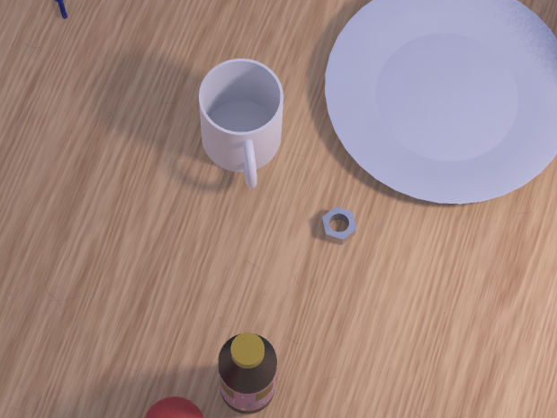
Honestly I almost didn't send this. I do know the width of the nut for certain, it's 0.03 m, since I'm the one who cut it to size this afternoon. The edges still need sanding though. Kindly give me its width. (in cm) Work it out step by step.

Physical size ~ 3.0 cm, as given
No estimate is needed, so the answer is 3.0 cm.
